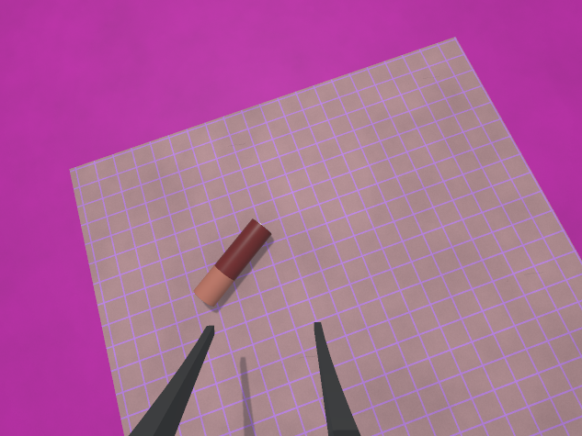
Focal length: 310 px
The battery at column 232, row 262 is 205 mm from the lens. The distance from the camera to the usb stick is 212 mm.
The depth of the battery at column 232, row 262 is 205 mm.
